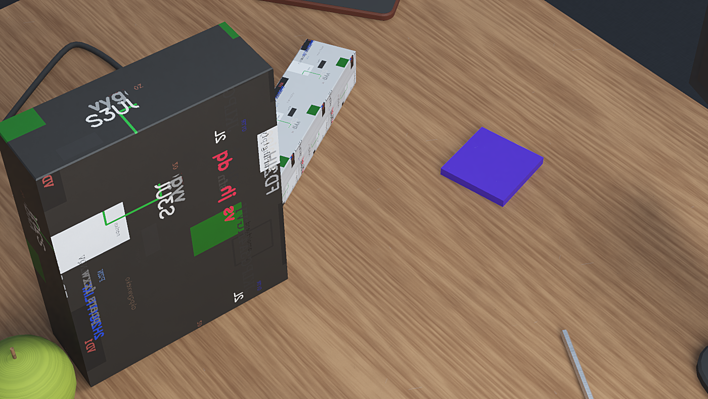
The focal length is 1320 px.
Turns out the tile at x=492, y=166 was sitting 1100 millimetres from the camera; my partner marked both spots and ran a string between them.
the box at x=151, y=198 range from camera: 874 millimetres.
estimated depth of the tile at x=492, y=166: 1100 millimetres.
